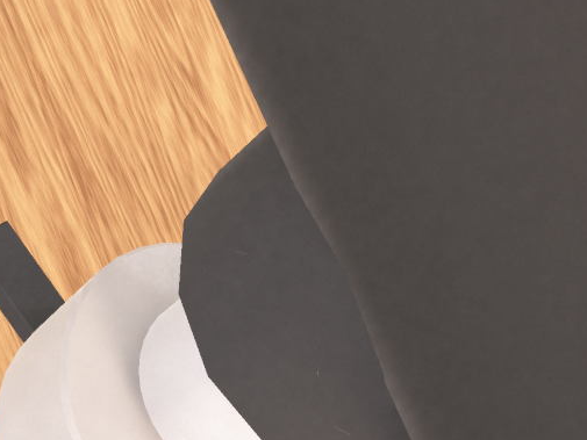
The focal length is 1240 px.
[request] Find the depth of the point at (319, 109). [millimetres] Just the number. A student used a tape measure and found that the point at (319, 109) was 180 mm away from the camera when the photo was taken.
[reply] 180
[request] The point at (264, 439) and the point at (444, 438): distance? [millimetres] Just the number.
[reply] 51
